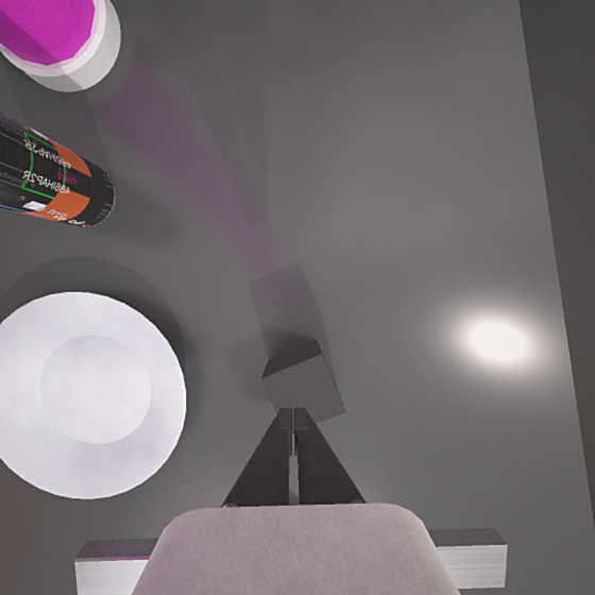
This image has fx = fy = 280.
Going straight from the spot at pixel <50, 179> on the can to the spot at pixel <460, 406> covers 34.6cm.
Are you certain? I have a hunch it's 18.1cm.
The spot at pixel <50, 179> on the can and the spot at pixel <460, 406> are 34.6cm apart.
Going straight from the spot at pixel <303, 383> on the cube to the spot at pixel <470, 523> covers 21.4cm.
